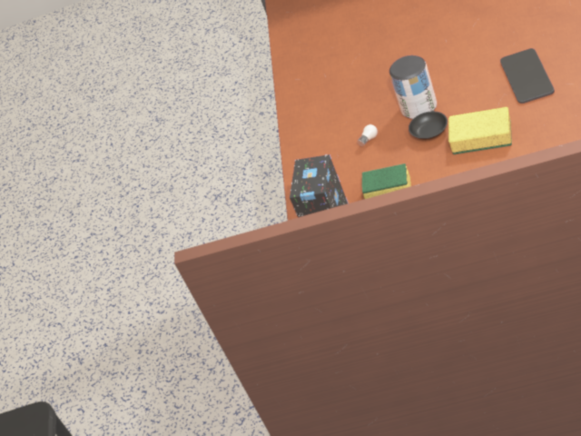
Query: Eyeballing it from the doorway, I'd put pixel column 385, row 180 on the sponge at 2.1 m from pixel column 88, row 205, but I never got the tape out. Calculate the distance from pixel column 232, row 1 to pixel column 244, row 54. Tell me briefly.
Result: ~0.37 m
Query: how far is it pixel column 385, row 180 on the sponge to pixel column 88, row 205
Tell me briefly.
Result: I'd say 1.84 m.
